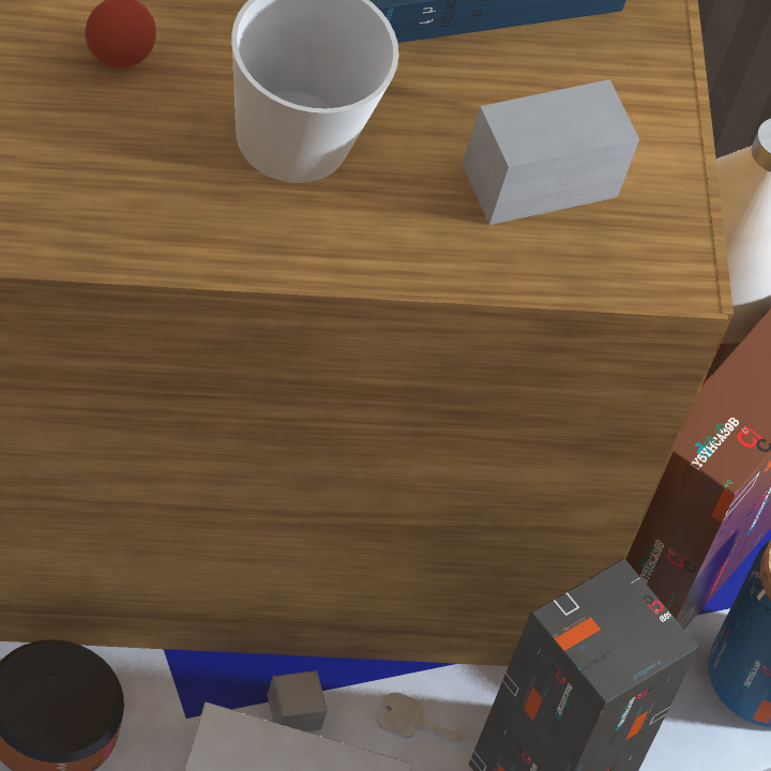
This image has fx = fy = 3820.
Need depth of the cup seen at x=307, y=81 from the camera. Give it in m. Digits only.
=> 2.13
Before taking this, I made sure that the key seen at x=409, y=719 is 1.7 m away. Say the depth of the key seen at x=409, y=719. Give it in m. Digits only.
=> 1.7
